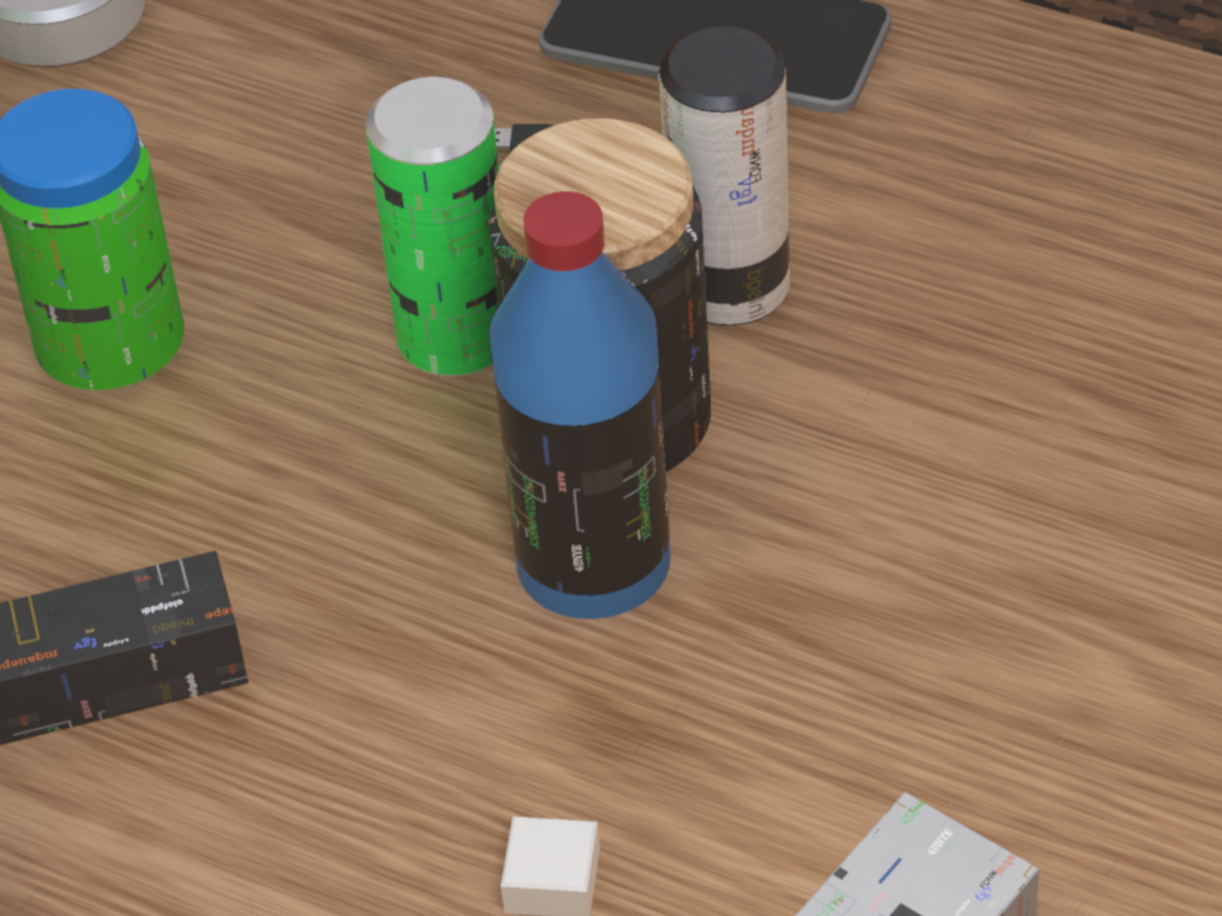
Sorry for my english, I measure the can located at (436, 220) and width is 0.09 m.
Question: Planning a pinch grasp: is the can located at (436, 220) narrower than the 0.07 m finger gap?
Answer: no

